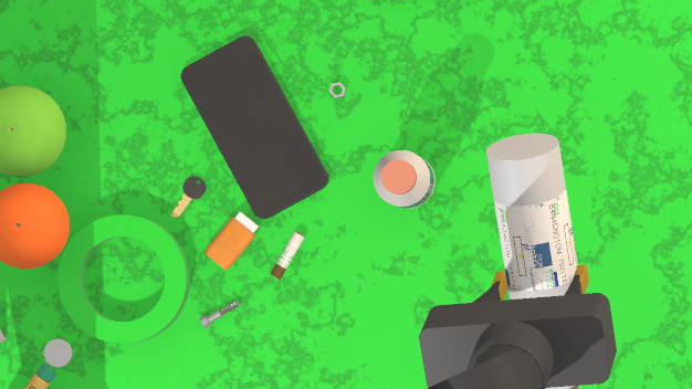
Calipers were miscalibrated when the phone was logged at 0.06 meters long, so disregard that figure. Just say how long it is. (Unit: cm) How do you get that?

Distance from the camera: about 340.5 cm
Endpoints: (213, 52), (296, 203)
Apparent size = sqrt((296 - 213)^2 + (203 - 52)^2) = 172 px
Focal length: about 3830 px
True size = distance from the camera * apparent size / focal length = 340.5 * 172 / 3830 = 15.3 cm
